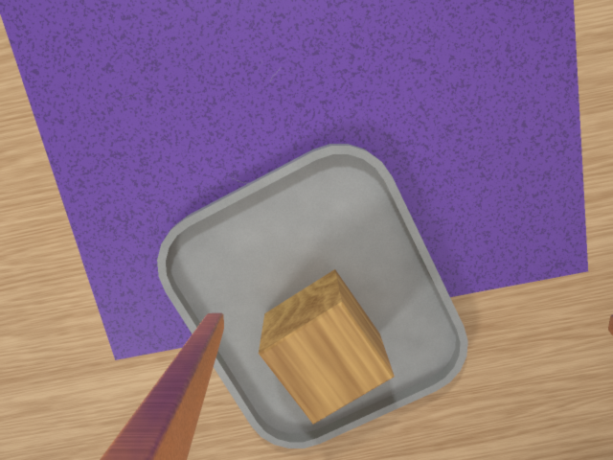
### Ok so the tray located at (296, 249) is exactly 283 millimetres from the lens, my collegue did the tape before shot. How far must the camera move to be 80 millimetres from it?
203 millimetres

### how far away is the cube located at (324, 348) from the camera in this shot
~245 millimetres

